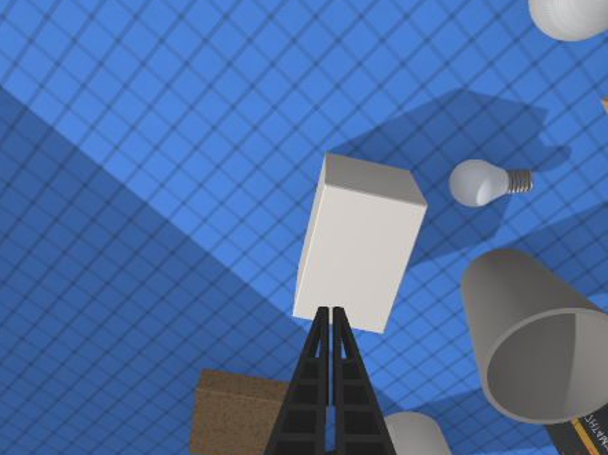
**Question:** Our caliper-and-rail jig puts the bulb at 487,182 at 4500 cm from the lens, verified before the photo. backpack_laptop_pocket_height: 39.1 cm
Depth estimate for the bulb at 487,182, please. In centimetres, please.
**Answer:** About 22.8 cm, going by the photo. Is 4500 cm a typo?

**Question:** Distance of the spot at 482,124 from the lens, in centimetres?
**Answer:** Estimated at 23.9 cm.

